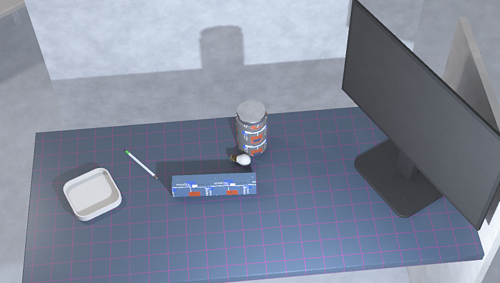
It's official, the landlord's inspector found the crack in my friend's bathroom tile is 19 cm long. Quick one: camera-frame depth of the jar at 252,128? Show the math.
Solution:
Actual size ≈ 7.9 cm
Edges: (236, 128), (266, 128)
Size in the image = 266 − 236 = 30 px
Focal length ≈ 780 px
Depth = focal length × actual size ÷ size in the image = 780 × 7.9 ÷ 30 = 205.4 cm
